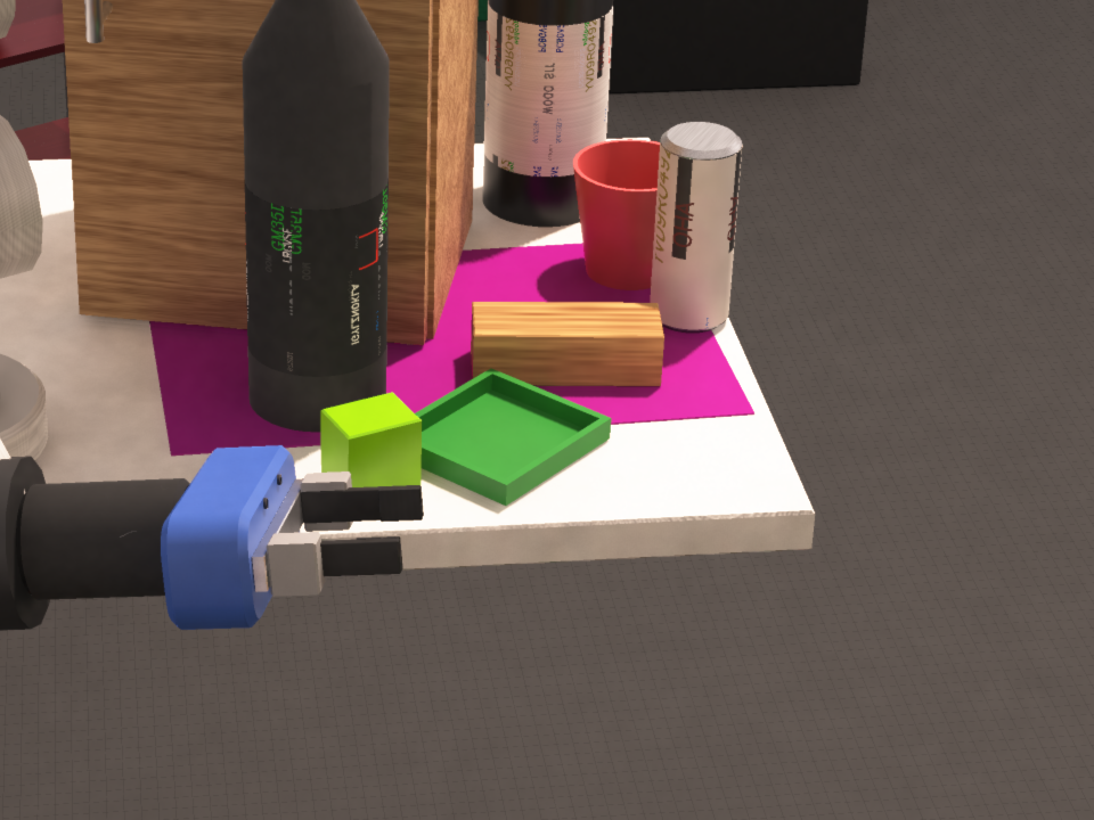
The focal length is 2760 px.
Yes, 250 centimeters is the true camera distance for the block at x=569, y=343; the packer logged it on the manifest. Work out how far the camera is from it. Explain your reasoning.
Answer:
Depth ≈ 250.0 cm, as given
No estimate is needed, so the answer is 250.0 cm.
